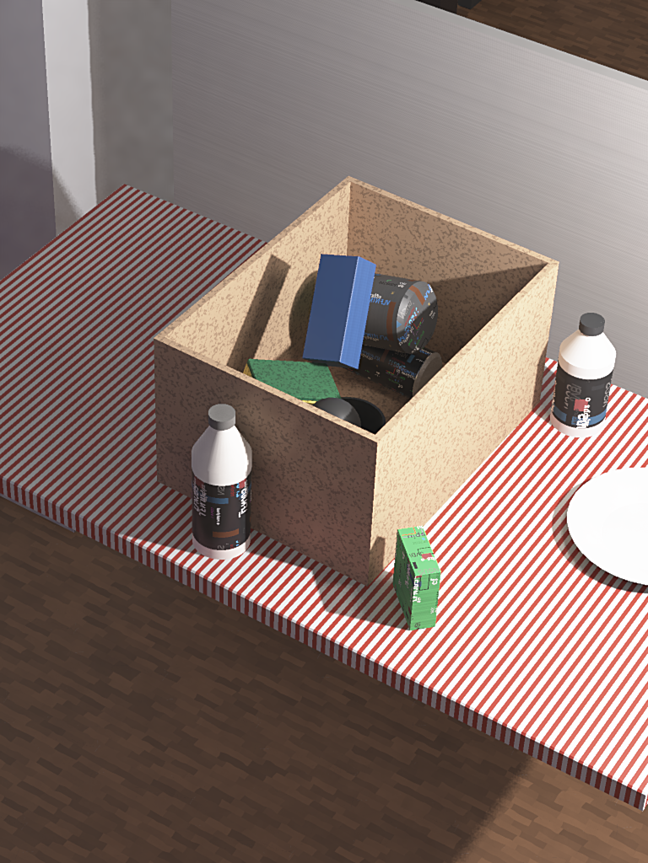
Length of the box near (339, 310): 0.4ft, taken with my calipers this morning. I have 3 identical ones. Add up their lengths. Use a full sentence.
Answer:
That would be 1.2ft.
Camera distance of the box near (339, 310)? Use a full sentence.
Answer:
The box near (339, 310) is at a depth of 7.5ft.
